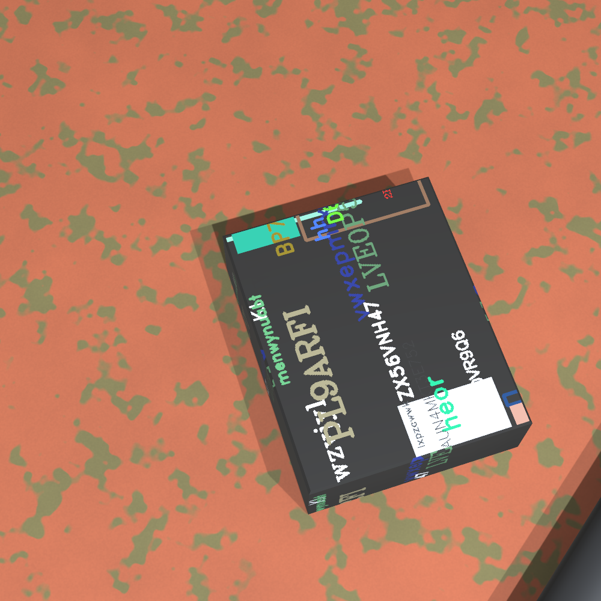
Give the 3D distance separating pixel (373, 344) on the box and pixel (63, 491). 11 cm.
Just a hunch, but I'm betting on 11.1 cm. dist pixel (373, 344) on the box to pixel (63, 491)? 11 cm.
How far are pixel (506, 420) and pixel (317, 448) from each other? 5.9 cm.
